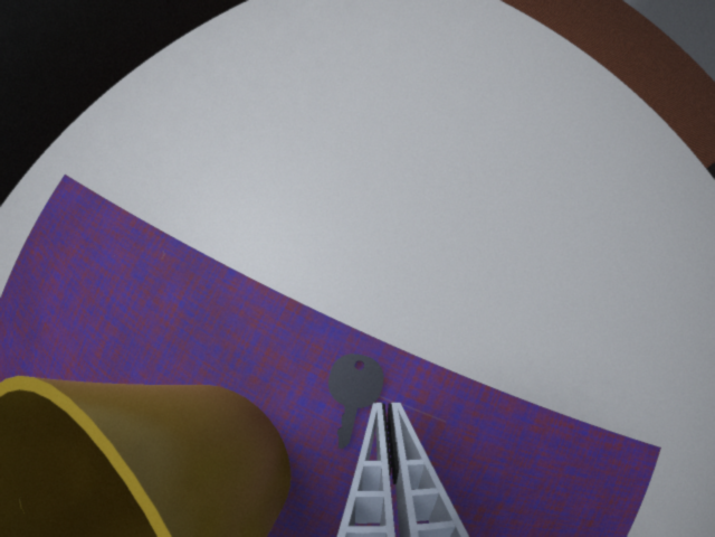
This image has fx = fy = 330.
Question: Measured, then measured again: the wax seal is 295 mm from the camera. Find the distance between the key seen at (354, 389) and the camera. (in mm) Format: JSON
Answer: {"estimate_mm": 130}

